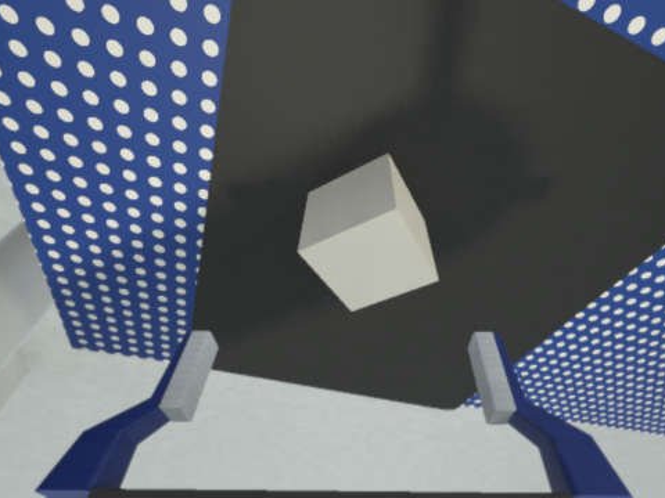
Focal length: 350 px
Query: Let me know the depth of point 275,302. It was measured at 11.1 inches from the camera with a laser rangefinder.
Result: 11.1 inches
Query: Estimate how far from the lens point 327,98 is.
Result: 6.9 inches
